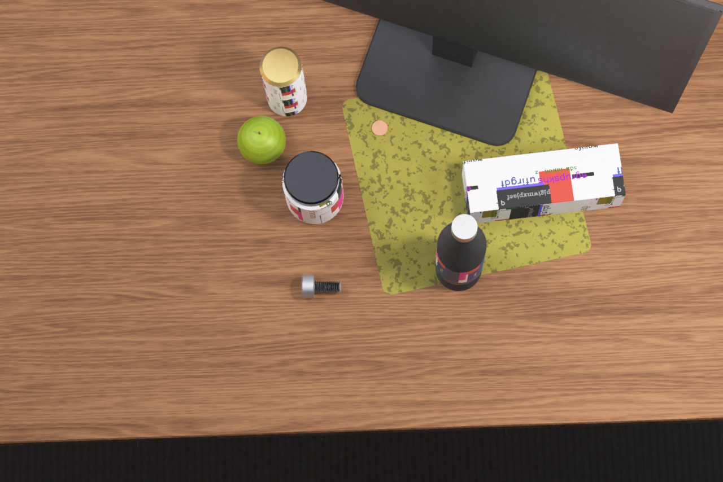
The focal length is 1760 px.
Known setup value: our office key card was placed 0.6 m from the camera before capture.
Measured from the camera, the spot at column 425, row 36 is 2.3 m away.
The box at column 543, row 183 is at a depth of 2.2 m.
